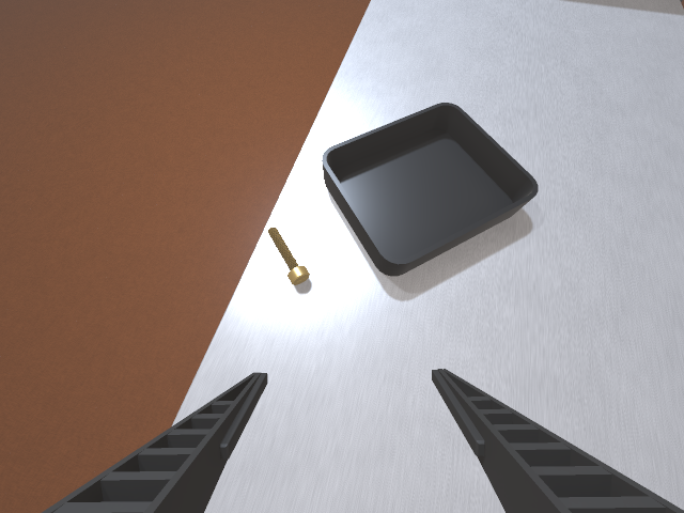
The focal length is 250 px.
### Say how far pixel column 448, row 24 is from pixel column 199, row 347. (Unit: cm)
about 134 centimeters

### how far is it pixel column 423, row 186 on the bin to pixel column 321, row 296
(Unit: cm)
about 27 centimeters

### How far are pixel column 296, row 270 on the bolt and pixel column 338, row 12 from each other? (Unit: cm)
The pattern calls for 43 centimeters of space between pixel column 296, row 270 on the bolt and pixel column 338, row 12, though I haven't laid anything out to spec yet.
about 249 centimeters

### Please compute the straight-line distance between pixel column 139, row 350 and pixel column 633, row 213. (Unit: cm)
about 150 centimeters

